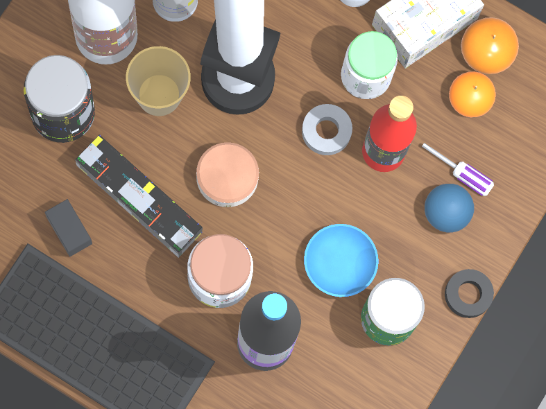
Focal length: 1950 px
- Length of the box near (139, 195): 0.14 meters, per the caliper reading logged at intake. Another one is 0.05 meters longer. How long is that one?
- 0.19 meters
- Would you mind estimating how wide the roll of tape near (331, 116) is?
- 0.05 meters
